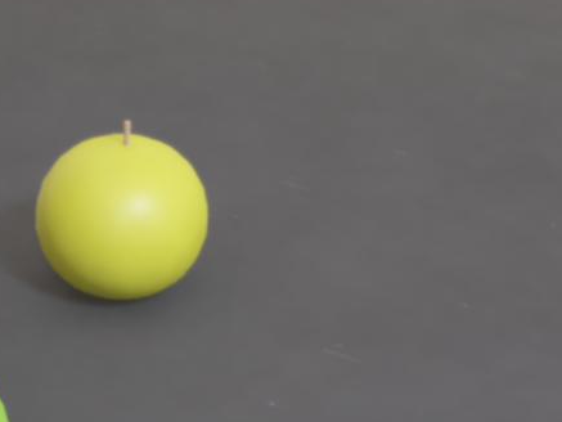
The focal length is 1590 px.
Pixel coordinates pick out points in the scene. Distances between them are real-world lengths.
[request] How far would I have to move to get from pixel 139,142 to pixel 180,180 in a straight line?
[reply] Approximately 0.025 m.
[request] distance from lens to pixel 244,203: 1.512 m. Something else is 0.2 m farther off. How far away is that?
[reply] 1.712 m.
